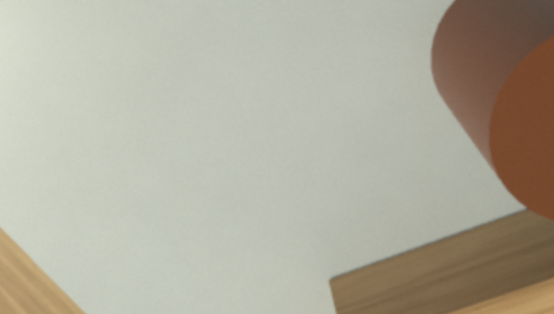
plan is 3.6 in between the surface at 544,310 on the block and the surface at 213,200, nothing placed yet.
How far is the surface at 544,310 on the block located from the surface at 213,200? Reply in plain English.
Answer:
About 3.1 in, straight-line.
